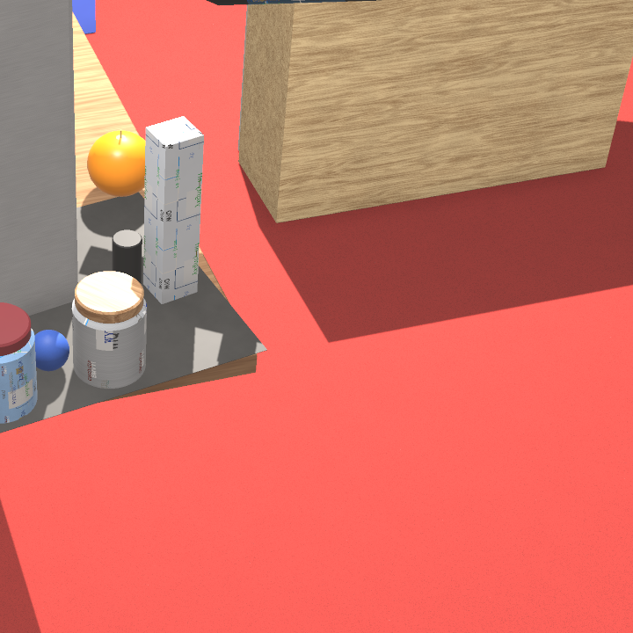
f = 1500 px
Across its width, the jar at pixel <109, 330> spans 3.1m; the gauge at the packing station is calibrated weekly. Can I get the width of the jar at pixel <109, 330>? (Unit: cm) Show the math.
3.1m can't be right, so I'll go by the picture.
Depth ≈ 149.3 cm
Opposite edges: (72, 330), (146, 330)
Size in pixels = 146 - 72 = 74 px
Actual size = depth × size in pixels / focal length = 149.3 × 74 / 1500 = 7.4 cm
